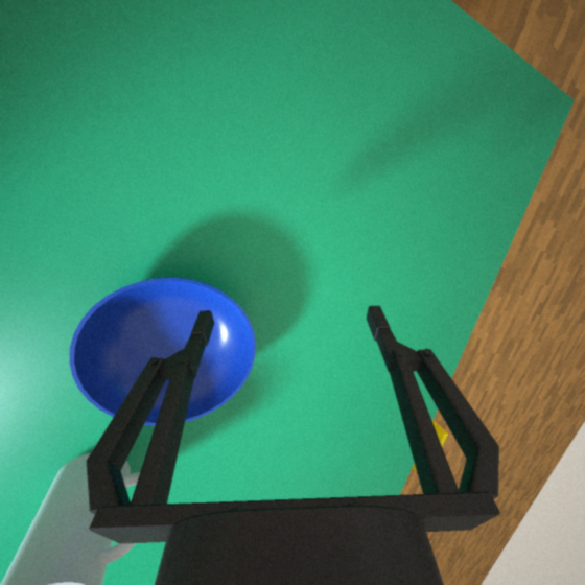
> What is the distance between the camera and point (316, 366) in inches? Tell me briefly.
13.2 inches.
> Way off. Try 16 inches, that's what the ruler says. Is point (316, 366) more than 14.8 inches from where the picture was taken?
yes
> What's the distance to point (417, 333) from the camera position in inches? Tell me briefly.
18.2 inches.
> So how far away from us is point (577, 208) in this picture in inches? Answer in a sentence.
That's 77.9 inches.
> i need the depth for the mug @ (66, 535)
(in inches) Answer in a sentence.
It's 9.7 inches away.
